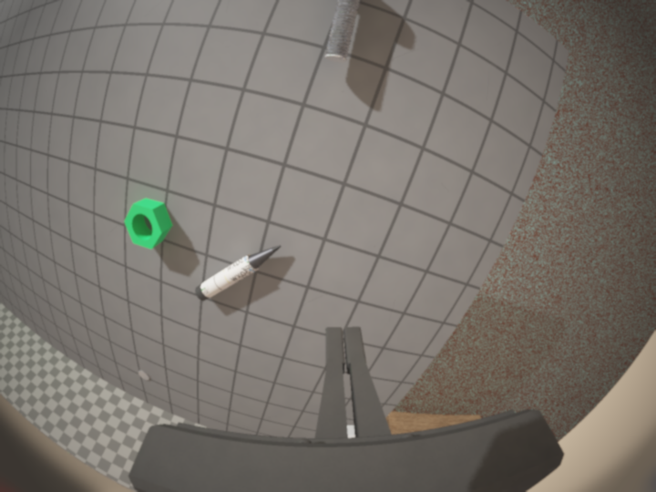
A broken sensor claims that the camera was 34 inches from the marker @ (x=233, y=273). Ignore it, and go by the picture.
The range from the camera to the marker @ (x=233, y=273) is 8.9 inches.
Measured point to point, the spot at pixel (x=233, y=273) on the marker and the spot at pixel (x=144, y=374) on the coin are 10.5 inches apart.
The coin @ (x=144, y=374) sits 12.3 inches from the camera.
